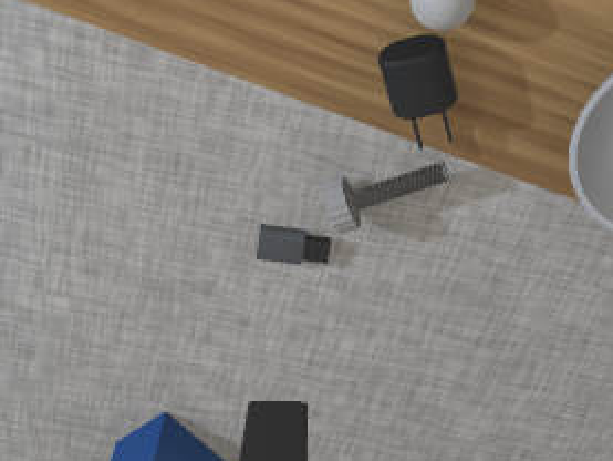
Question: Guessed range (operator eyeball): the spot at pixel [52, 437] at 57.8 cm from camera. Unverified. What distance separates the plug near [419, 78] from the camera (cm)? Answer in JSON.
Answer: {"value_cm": 37.5}

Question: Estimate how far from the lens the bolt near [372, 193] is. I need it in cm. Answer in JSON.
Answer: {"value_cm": 41.5}

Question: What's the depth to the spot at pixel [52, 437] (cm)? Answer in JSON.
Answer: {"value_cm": 53.1}

